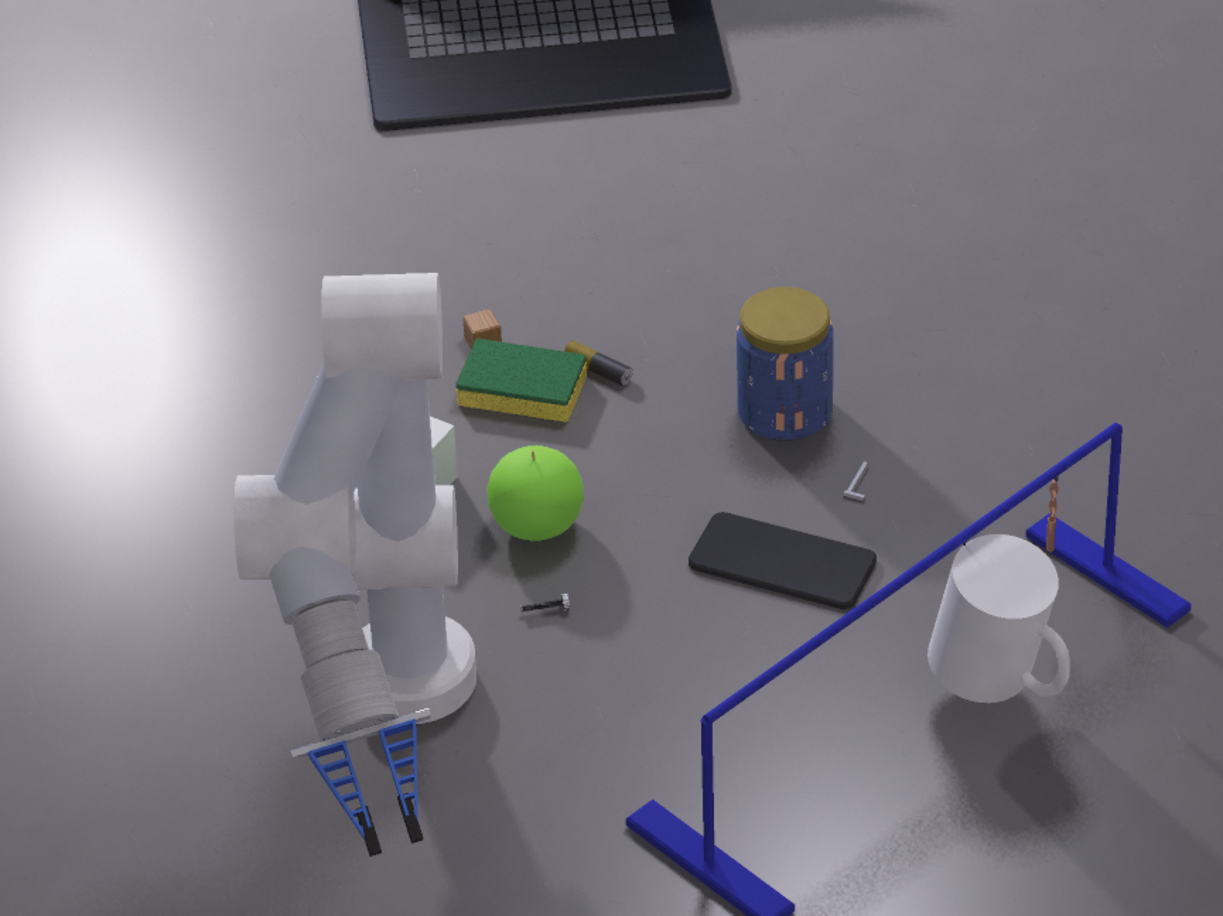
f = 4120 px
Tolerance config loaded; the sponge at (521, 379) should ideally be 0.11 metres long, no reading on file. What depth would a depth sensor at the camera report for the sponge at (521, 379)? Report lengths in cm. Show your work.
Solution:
True size ≈ 10.9 cm
Edges: (462, 370), (581, 389)
Apparent size = √((581 - 462)² + (389 - 370)²) = 121 px
Depth = focal length × true size / apparent size = 4120 × 10.9 / 121 = 371.1 cm
